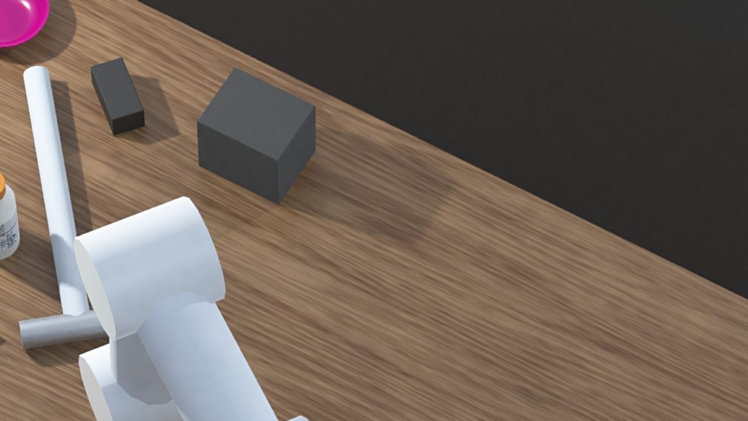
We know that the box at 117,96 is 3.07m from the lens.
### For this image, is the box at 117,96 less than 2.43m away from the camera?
no

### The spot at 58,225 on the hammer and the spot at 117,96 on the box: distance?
0.11m

